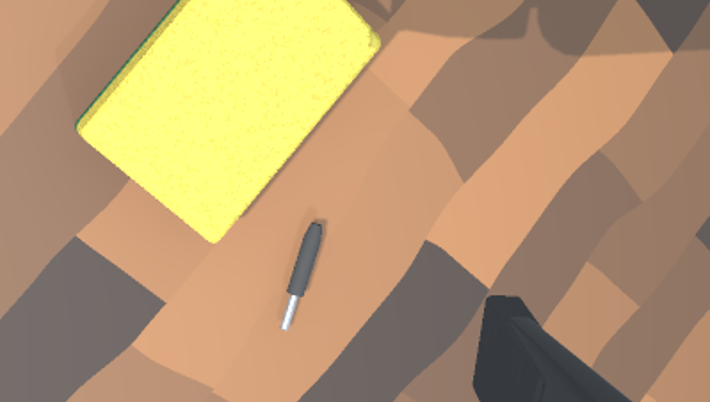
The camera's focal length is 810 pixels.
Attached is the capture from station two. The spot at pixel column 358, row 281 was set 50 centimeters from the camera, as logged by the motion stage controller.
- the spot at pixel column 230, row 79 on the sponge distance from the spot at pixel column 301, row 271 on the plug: 12.5 centimeters.
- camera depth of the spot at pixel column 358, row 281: 50 centimeters.
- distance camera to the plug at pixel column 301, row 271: 47 centimeters.
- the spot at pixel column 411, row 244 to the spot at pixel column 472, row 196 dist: 5 centimeters.
